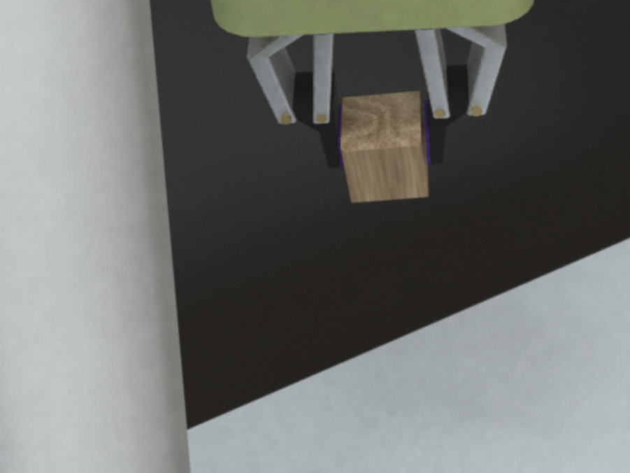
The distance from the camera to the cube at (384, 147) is 0.502 m.
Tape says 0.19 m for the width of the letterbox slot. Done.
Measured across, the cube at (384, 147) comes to 0.036 m.
